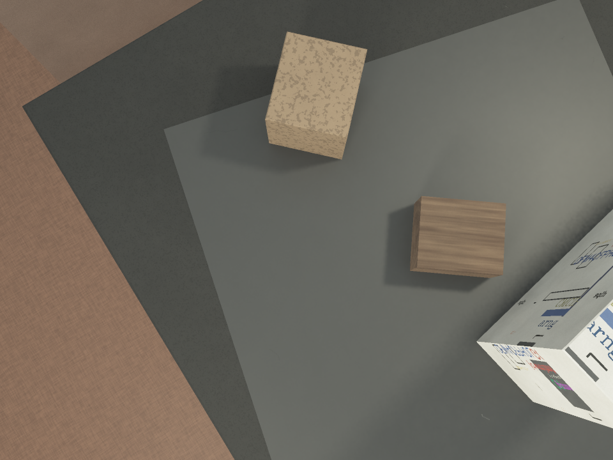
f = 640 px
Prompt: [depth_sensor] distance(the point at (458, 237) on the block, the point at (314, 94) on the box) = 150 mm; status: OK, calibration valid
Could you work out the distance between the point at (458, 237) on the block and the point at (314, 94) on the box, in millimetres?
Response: It comes to 150 millimeters.

